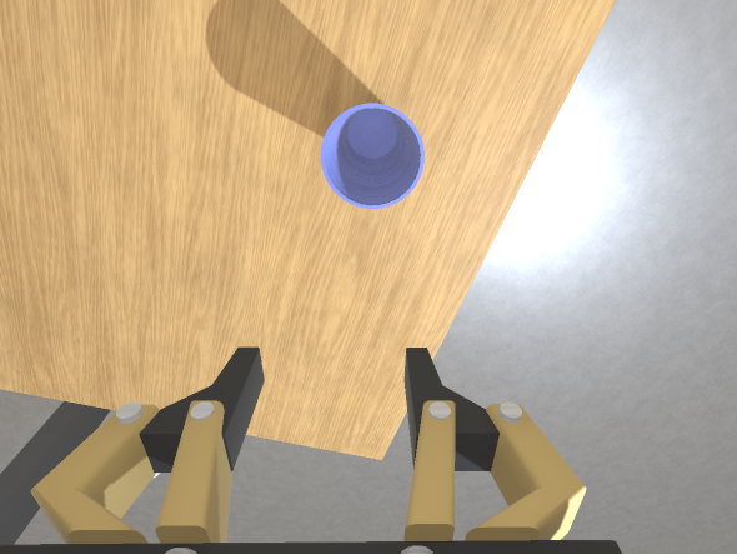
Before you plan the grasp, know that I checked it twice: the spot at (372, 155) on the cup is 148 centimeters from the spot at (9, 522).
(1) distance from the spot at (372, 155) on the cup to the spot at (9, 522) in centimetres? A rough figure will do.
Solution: 148 centimeters
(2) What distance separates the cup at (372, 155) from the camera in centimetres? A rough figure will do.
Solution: approx. 35 centimeters
